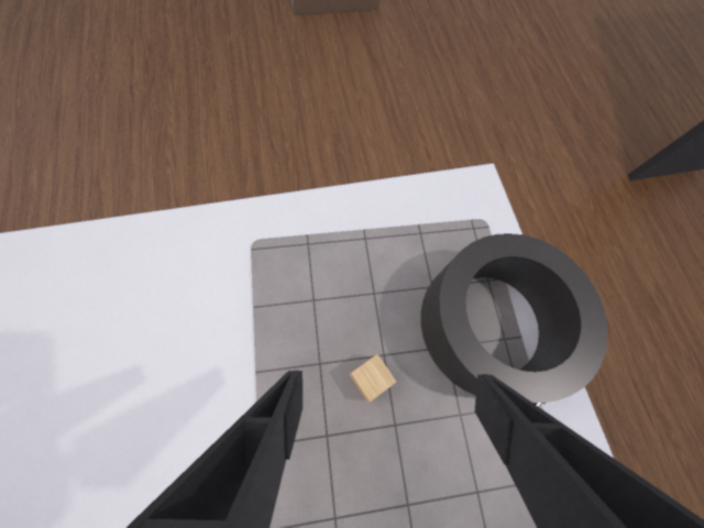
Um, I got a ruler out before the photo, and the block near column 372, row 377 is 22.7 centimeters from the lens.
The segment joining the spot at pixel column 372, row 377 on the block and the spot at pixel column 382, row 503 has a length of 7.9 centimeters.
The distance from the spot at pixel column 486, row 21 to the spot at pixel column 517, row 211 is 109 centimeters.
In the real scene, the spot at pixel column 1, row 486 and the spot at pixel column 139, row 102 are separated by 159.5 centimeters, point to point.
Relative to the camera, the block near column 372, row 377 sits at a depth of 22.7 centimeters.
